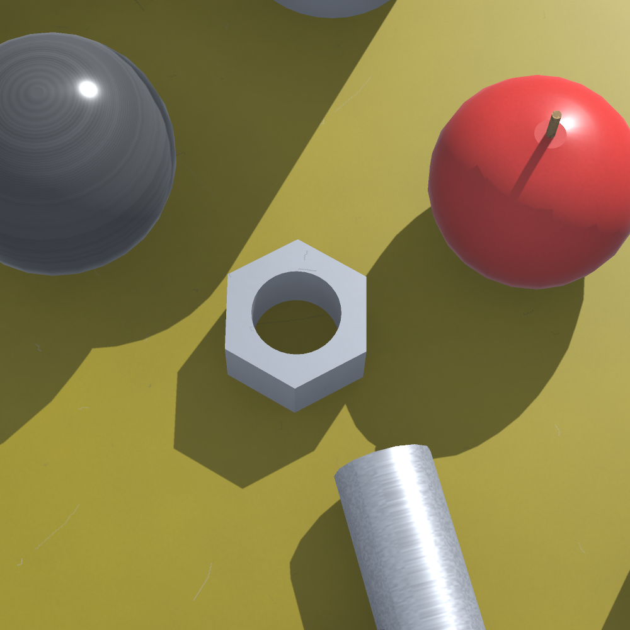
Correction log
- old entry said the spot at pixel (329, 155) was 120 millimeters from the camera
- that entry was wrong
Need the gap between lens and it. 460 millimeters.
